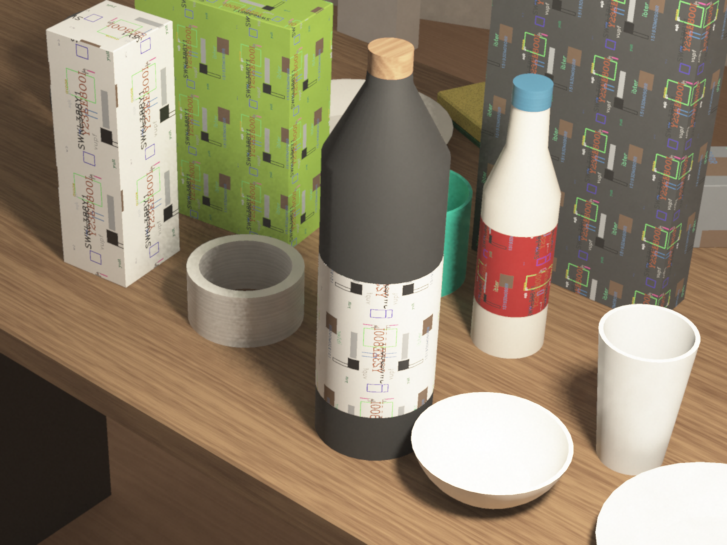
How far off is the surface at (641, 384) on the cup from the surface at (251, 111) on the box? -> 431 mm
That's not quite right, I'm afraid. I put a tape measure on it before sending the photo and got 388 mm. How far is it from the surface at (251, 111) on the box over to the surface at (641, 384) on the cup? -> 388 mm
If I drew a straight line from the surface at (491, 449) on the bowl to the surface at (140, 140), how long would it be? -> 344 mm
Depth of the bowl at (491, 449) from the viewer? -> 1068 mm
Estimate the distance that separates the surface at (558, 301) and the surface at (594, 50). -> 202 mm
